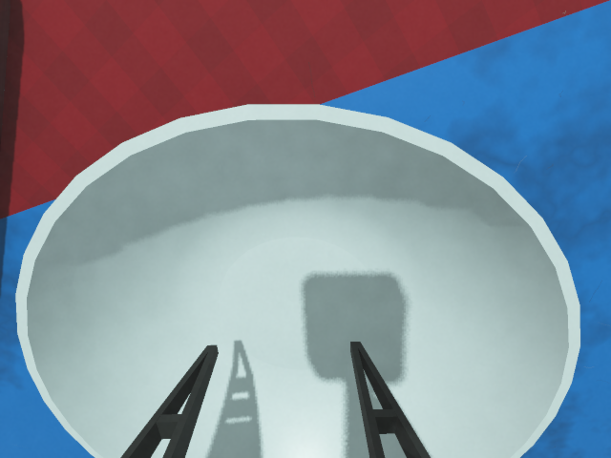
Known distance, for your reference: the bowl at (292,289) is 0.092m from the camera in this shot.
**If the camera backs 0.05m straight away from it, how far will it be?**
0.142m

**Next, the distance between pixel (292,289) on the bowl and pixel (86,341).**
0.057m

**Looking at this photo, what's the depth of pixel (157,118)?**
0.077m

